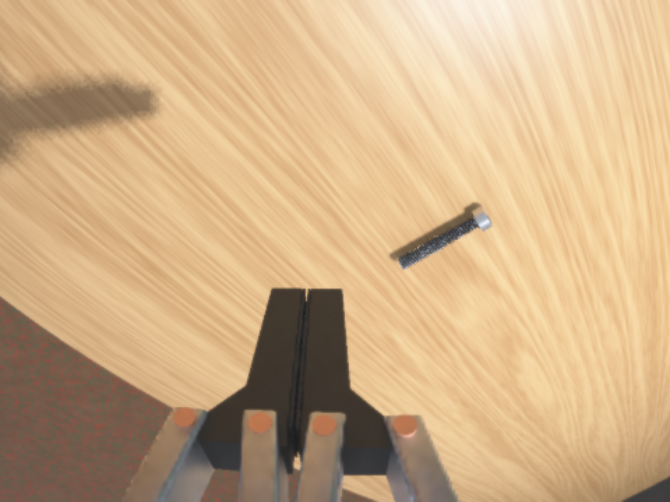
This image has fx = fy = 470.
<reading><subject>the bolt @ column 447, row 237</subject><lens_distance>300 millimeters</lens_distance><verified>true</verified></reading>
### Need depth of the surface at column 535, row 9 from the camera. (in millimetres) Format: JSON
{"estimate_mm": 211}

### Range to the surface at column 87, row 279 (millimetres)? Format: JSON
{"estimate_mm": 307}

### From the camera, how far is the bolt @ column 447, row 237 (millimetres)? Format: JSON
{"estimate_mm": 300}

